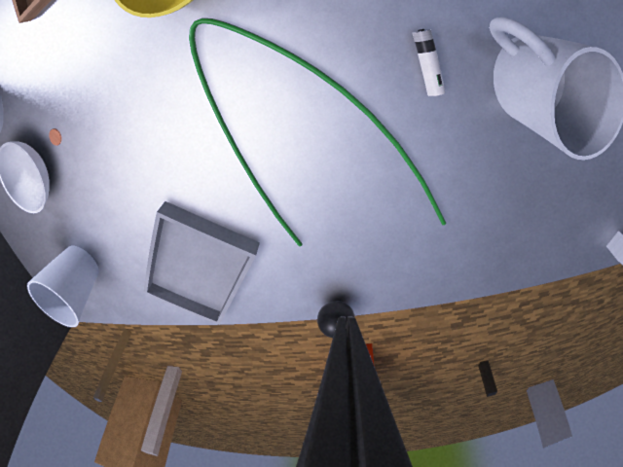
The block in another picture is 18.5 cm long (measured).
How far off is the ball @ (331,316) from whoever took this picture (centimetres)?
32.7
